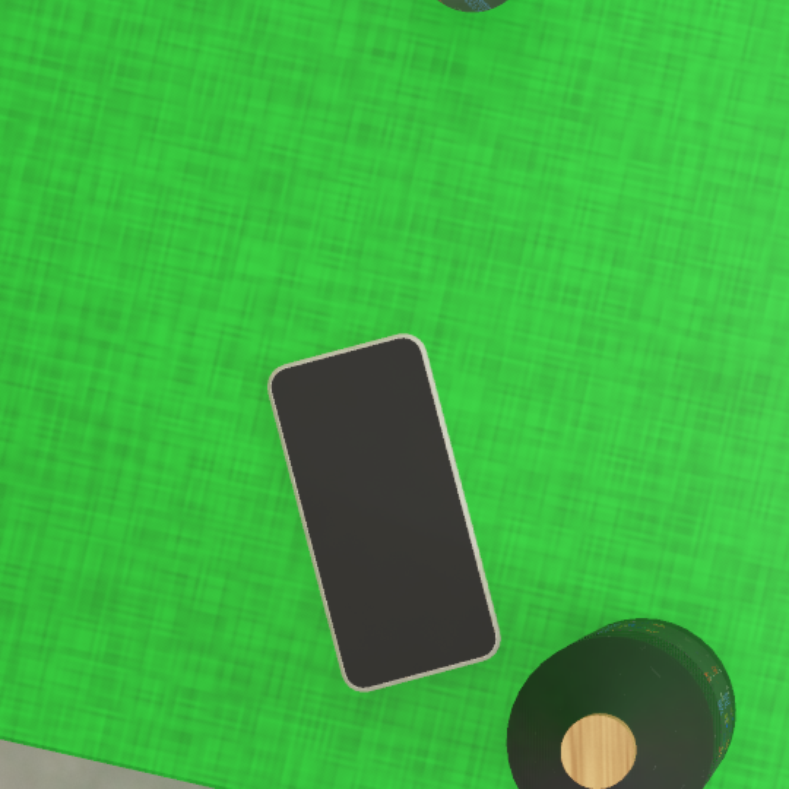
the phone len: 0.16 m
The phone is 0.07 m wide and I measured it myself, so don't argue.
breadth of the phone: 0.07 m
